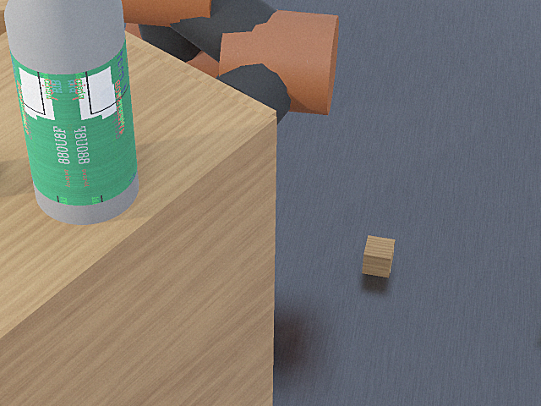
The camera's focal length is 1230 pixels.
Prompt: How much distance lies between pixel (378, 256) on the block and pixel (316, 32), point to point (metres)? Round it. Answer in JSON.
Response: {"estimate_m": 0.27}

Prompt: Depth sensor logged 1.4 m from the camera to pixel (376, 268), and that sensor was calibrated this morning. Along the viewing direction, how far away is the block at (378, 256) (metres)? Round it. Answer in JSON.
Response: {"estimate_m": 1.39}

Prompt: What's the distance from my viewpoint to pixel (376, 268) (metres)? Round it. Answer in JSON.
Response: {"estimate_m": 1.4}

